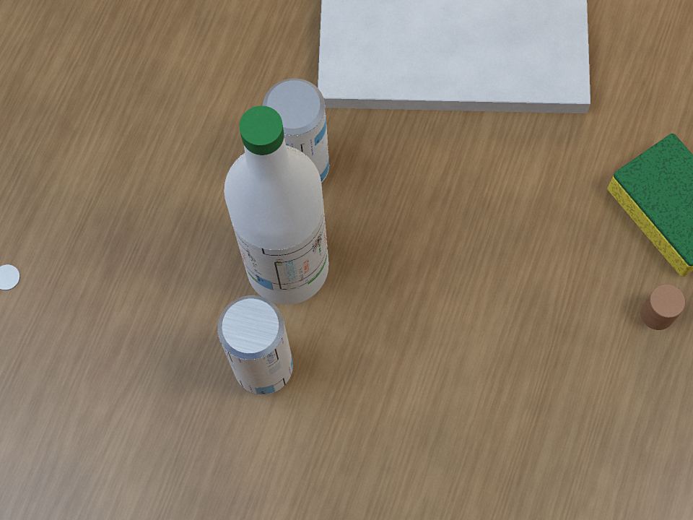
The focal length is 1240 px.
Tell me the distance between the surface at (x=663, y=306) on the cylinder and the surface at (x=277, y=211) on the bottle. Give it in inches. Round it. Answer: 14 inches or so.
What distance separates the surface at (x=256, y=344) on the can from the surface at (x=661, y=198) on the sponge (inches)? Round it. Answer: It's about 16 inches.
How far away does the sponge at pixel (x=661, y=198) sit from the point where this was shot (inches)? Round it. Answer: Somewhere near 44 inches.
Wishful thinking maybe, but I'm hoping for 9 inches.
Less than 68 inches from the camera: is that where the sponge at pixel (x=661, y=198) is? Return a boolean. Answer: True
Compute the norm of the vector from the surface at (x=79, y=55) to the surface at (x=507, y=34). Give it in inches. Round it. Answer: It comes to 16 inches.
